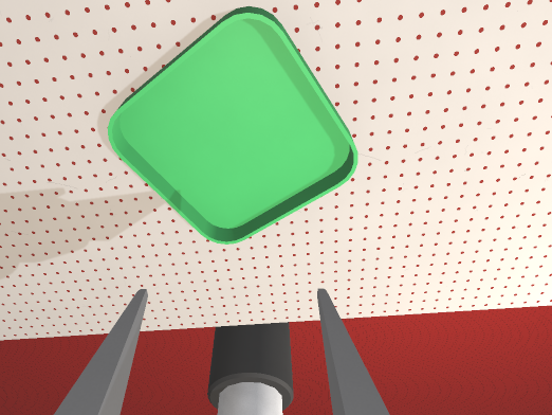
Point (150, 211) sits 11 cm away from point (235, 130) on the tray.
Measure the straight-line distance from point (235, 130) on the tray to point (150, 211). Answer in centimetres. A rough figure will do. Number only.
11
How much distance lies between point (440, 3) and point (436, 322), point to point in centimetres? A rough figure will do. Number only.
157
